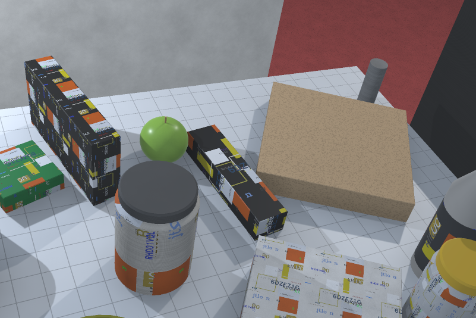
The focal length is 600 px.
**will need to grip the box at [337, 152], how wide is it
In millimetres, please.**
221

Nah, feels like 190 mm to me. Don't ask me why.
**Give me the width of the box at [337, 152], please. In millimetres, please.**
221

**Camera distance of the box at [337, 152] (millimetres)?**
869

